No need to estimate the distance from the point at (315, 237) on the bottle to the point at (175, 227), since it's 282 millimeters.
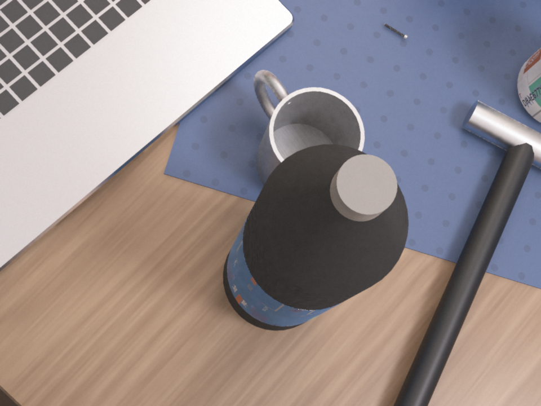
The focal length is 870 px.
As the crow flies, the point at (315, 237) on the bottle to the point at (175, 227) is 282 millimeters.
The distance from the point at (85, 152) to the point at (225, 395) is 226 millimeters.
